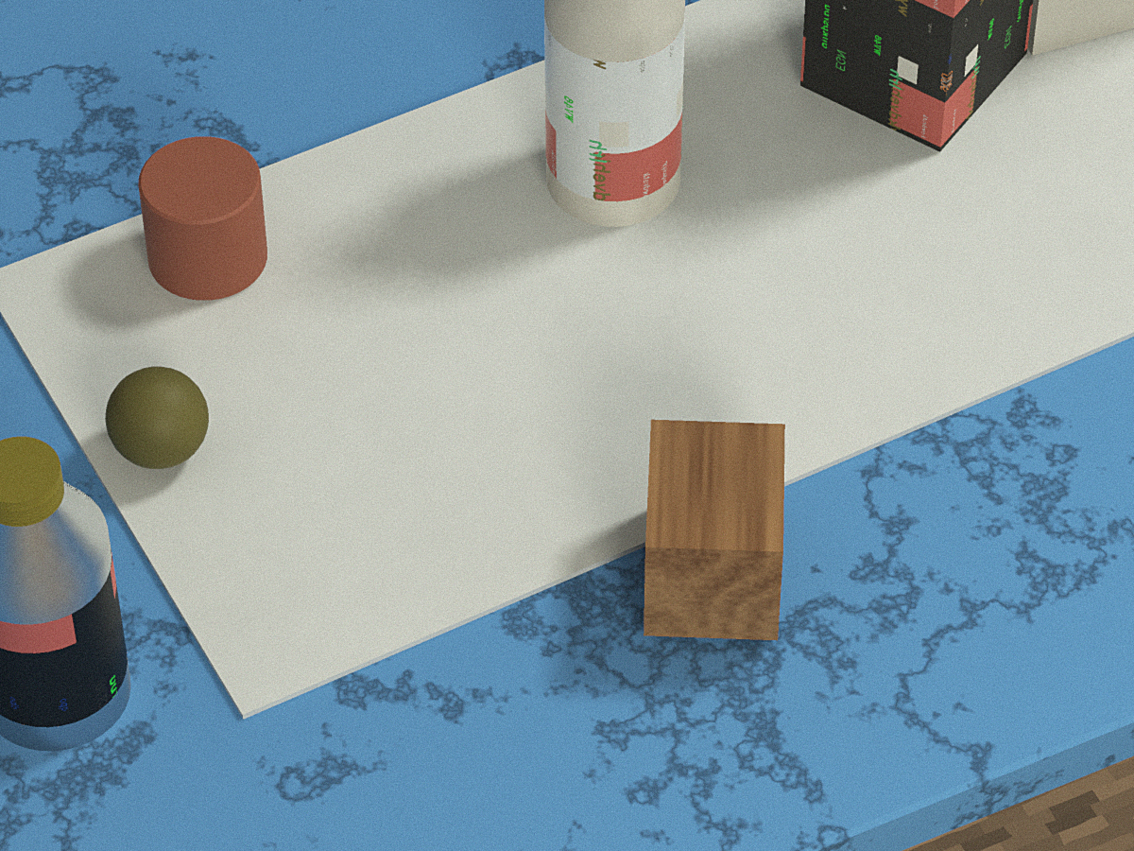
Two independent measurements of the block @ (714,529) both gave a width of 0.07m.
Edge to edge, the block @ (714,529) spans 0.07m.
